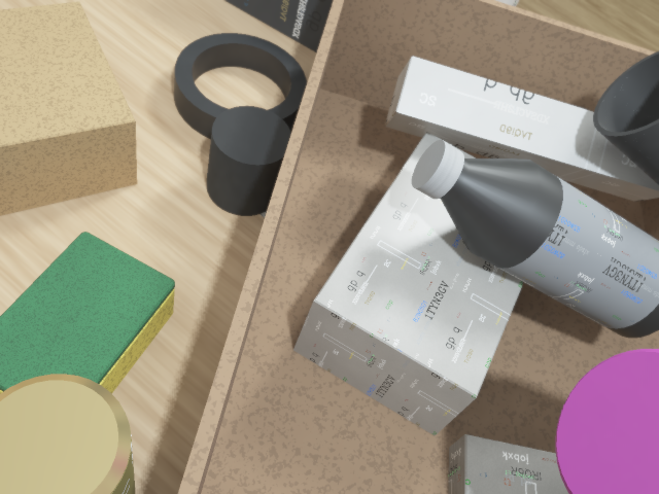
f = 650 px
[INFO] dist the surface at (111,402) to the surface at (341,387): 19cm
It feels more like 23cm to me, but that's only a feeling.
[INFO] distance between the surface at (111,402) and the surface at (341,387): 19cm
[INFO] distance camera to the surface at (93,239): 37cm
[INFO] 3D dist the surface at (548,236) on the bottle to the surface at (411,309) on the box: 8cm
